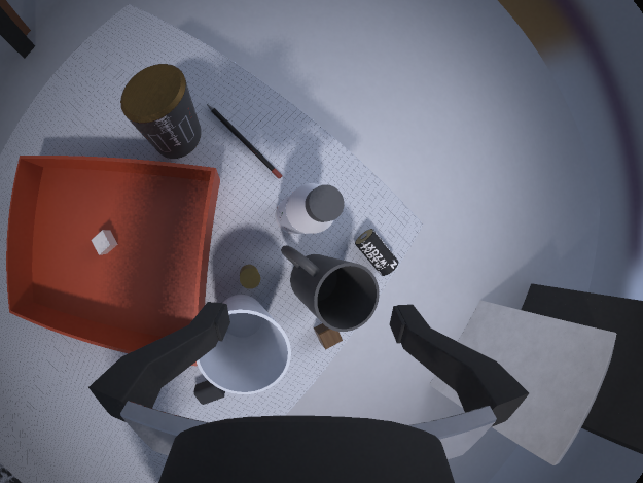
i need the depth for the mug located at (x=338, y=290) 32.7 cm.
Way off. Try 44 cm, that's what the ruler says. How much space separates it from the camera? 44 cm.
